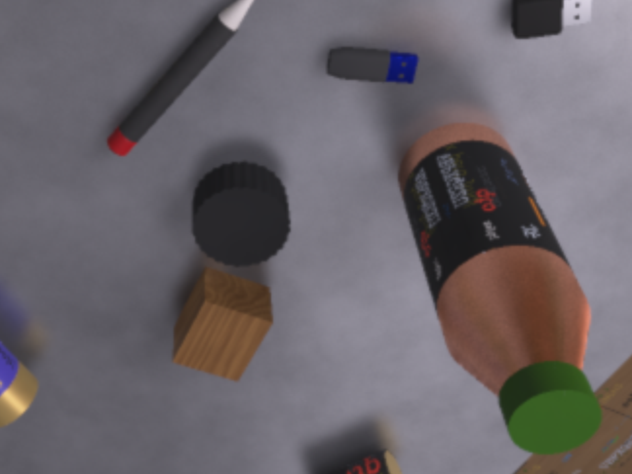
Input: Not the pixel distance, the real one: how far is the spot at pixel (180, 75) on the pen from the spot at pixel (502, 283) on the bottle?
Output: 15.2 cm.
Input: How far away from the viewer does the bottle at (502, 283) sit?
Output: 34.4 cm.
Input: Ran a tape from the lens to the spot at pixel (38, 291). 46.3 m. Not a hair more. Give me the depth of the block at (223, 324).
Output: 45.2 cm.
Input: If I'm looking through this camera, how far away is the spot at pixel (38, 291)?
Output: Roughly 46.3 cm. The 46.3 m figure must have the wrong number or unit.
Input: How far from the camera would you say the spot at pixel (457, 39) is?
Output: 40.4 cm.
